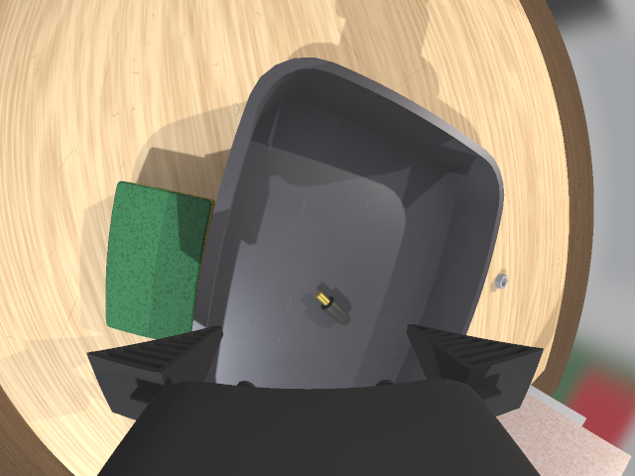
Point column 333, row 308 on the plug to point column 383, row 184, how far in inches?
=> 3.8 inches.
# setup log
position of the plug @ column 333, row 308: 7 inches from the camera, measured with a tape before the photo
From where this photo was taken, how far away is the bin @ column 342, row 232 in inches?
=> 7.3 inches.
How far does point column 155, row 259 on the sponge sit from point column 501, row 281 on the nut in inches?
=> 12.7 inches.
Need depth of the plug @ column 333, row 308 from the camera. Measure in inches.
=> 7 inches.
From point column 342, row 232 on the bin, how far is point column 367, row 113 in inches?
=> 3.3 inches.
